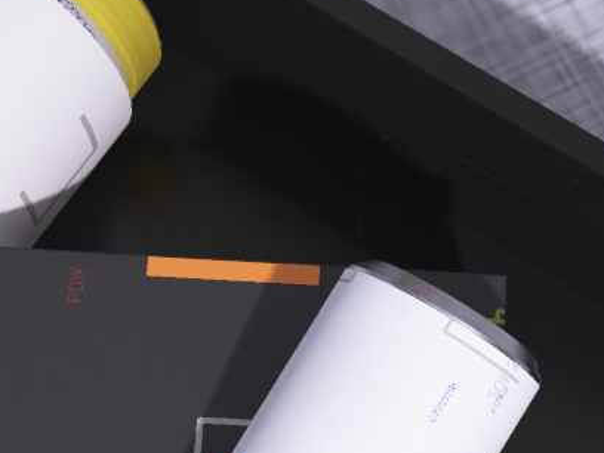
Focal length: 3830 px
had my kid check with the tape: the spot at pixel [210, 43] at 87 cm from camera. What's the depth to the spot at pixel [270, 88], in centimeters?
~87 cm
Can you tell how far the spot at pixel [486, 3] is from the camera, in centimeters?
~89.2 cm
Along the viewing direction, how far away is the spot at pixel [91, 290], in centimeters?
~78.6 cm
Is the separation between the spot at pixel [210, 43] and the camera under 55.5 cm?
no
